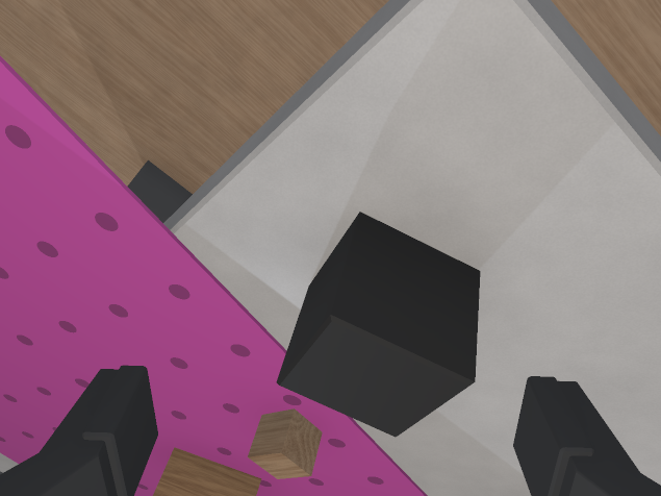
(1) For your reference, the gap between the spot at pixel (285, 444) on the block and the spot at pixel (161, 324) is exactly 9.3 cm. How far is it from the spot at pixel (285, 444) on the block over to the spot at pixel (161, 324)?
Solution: You said it's 9.3 cm.
